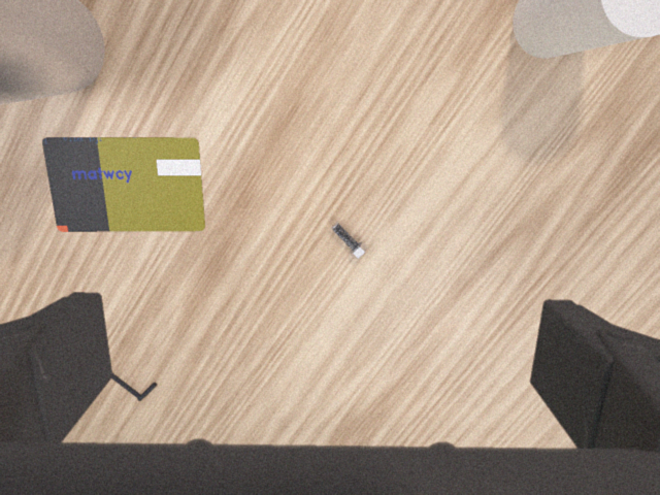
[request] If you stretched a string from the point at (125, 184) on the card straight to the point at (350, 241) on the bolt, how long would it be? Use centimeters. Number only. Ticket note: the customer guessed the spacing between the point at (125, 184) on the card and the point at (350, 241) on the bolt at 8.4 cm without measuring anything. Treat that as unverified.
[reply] 13.3
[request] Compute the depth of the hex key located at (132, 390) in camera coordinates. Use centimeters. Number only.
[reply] 30.1
